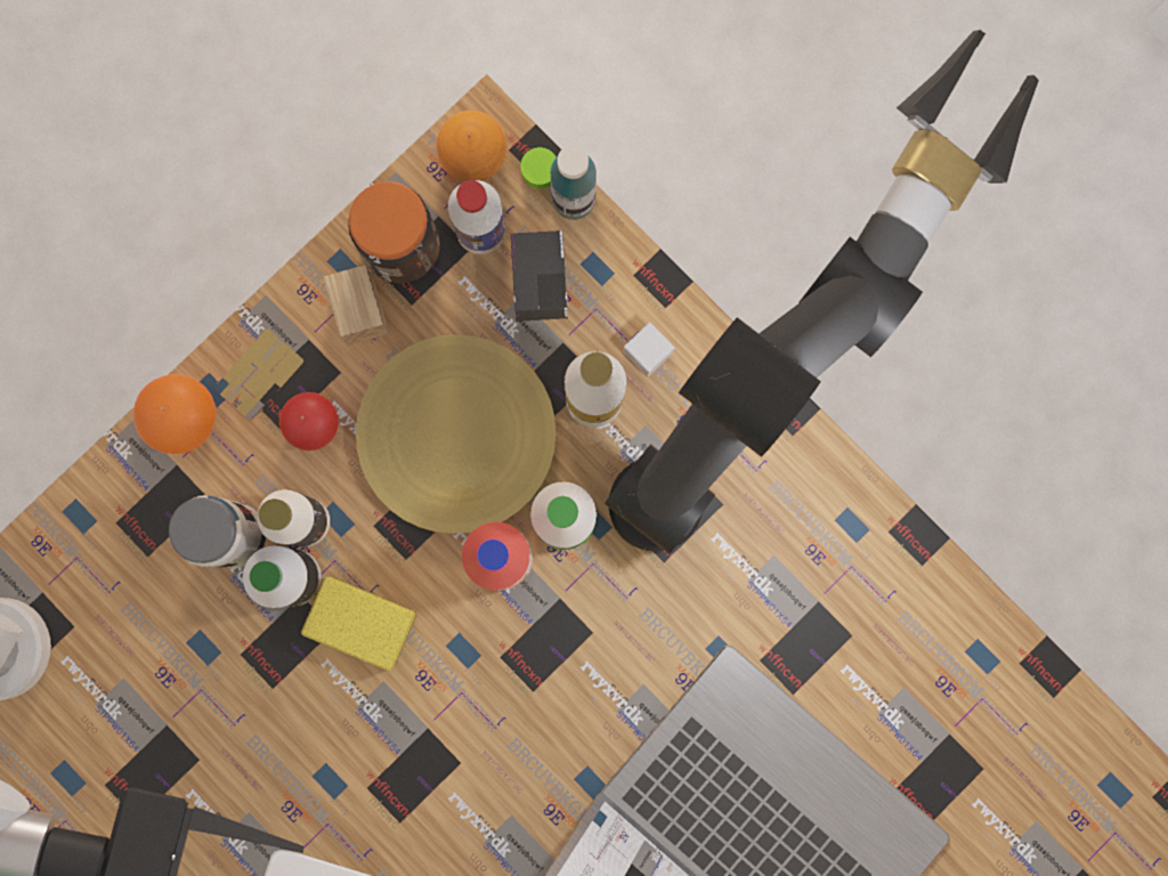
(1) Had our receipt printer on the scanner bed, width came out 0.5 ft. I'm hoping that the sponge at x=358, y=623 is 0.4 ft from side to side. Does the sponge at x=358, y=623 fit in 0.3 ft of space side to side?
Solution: Yes.
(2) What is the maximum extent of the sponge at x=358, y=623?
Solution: 0.3 ft.
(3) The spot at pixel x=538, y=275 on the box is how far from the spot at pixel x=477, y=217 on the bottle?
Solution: 0.3 ft.
